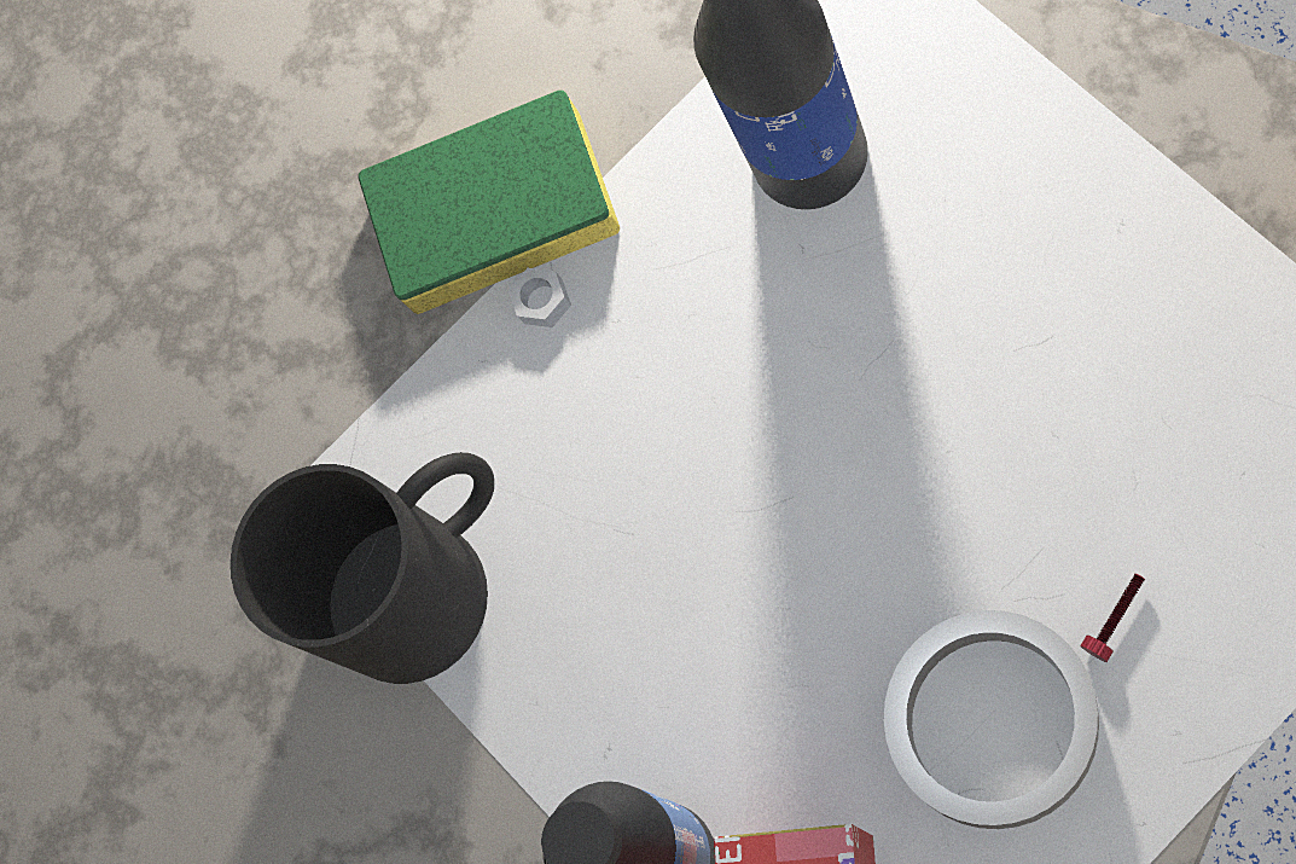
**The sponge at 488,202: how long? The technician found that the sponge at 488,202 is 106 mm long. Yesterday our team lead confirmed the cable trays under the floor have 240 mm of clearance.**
From what you told me, 106 mm.

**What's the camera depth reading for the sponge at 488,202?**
Depth: 935 mm.

